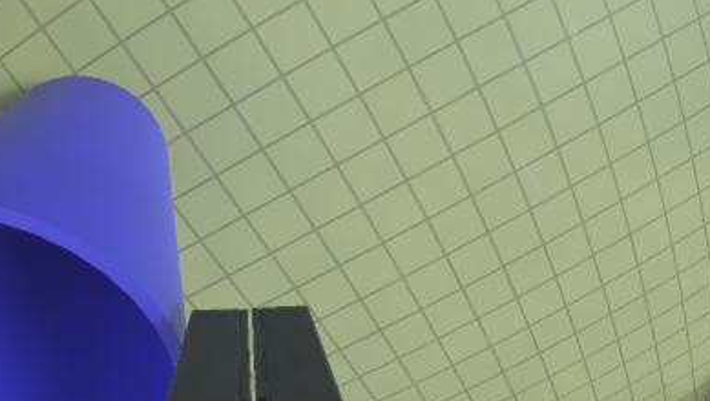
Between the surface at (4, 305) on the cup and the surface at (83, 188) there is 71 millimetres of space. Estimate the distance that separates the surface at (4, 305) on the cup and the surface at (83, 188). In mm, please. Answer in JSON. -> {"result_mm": 71}
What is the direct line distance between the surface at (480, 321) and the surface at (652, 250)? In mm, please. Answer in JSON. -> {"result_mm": 70}
